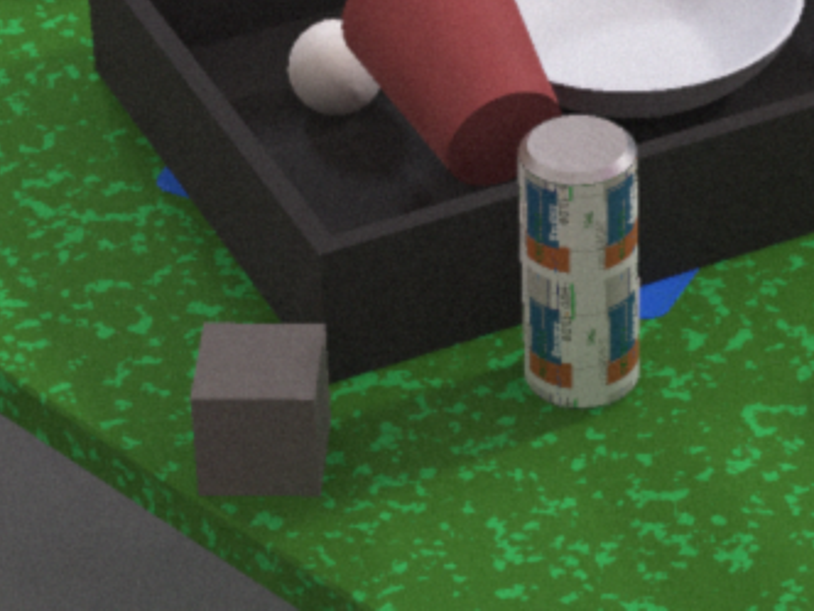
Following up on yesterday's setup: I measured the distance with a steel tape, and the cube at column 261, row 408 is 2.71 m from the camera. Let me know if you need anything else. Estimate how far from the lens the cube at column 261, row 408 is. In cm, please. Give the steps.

Distance from the camera ≈ 271.0 cm (your figure)
There's nothing to calculate: the depth is 271.0 cm.
